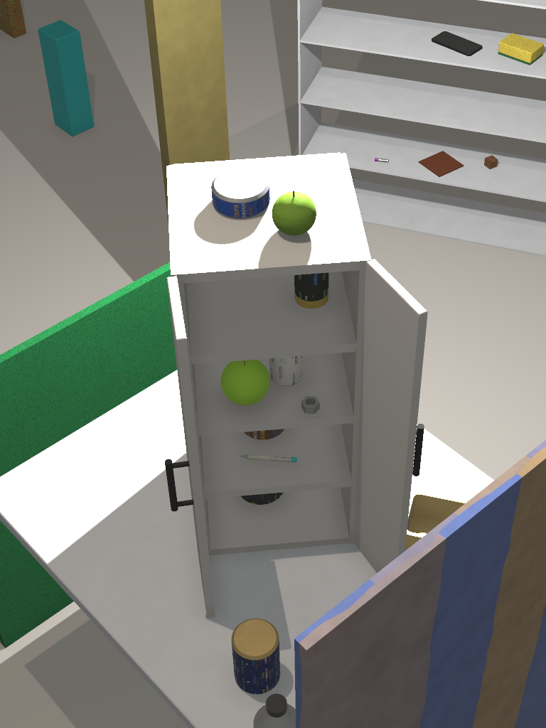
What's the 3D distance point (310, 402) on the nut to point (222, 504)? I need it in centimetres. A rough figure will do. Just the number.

36

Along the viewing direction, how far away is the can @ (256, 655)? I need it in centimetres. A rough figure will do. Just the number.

175

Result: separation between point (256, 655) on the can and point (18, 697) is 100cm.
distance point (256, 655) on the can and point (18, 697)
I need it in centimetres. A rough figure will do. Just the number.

100

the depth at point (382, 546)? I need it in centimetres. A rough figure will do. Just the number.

183

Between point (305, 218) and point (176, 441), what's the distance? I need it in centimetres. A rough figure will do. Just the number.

72

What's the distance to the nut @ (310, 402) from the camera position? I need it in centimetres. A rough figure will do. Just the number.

174

